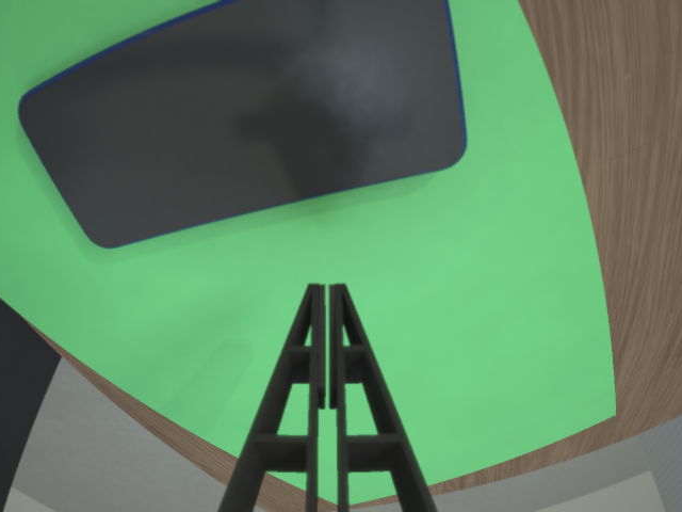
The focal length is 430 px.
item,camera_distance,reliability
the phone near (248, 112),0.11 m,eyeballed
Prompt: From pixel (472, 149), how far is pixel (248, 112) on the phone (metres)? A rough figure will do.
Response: 0.08

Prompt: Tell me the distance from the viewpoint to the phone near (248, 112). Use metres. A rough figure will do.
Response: 0.13

